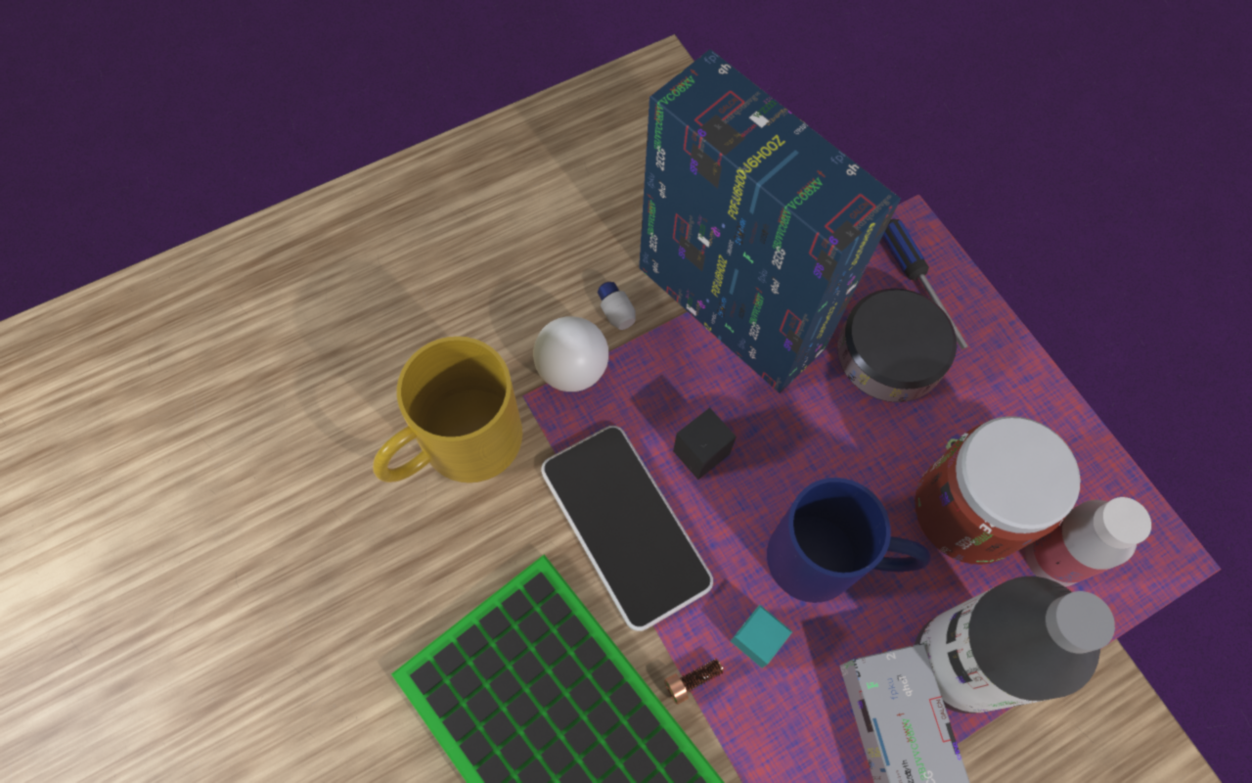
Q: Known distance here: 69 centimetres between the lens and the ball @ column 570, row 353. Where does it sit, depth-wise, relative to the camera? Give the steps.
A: Depth = 69.0 cm (from the question)
So the depth is 69.0 cm.
